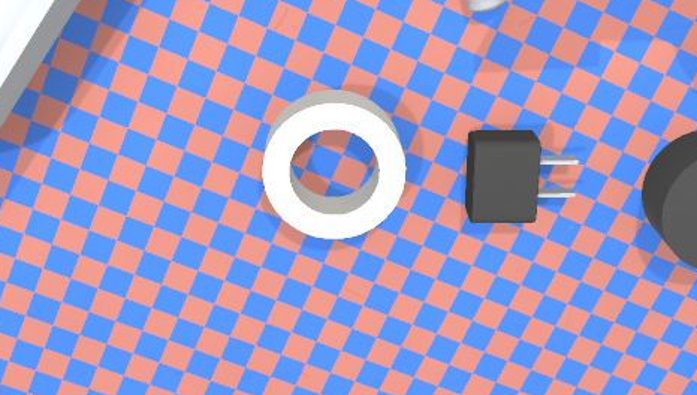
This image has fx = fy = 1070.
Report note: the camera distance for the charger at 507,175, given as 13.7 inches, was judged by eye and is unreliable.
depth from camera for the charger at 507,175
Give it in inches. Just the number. 15
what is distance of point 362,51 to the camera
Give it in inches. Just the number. 15.1
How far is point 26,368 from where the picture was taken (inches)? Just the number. 16.6
